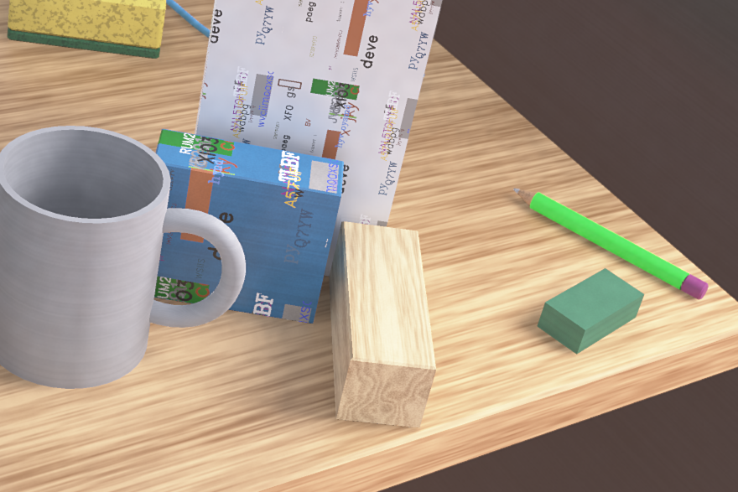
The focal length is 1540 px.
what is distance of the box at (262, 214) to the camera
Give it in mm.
That's 686 millimetres.
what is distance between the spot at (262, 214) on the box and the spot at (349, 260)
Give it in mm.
approx 48 millimetres
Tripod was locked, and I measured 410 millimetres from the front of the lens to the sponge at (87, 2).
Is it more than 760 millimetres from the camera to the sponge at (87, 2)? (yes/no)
no
